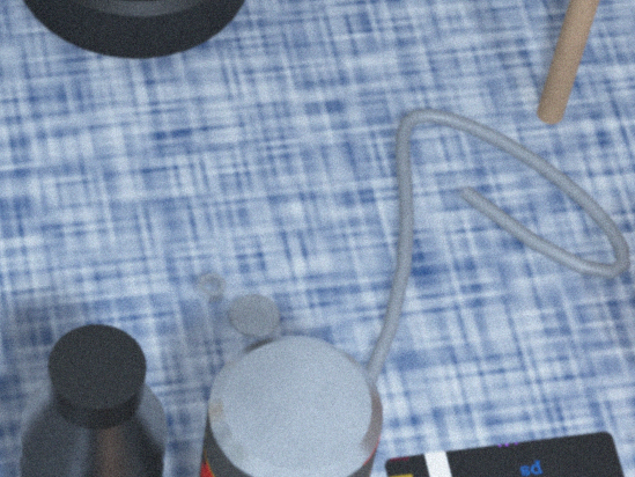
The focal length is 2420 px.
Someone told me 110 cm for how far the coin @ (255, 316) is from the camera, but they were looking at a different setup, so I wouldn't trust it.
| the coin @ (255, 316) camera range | 90 cm |
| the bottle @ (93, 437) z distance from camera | 74 cm |
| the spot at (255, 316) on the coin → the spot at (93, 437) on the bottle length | 17 cm |
